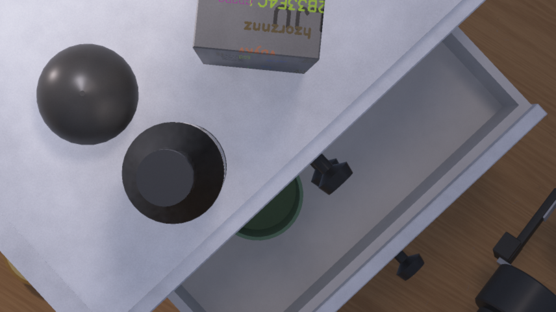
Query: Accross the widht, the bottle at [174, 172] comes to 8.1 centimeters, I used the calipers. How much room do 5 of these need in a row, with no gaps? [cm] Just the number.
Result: 40.5
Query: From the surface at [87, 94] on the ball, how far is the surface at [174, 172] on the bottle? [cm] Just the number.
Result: 24.6
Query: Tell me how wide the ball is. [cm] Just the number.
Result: 8.9
